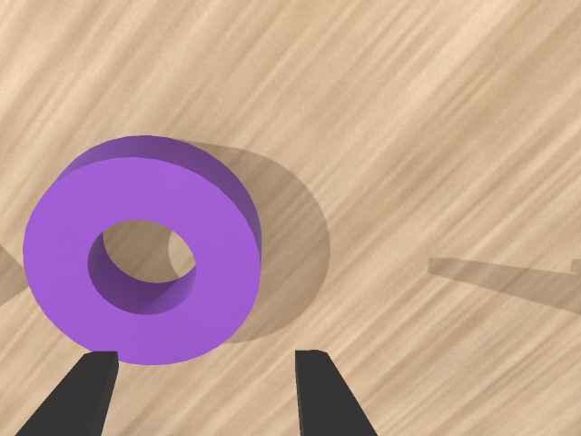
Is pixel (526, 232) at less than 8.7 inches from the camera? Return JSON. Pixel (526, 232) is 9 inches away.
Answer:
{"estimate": false}
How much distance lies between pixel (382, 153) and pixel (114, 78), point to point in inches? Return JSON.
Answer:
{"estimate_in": 3.4}
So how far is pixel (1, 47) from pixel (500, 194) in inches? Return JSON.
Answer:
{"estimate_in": 6.4}
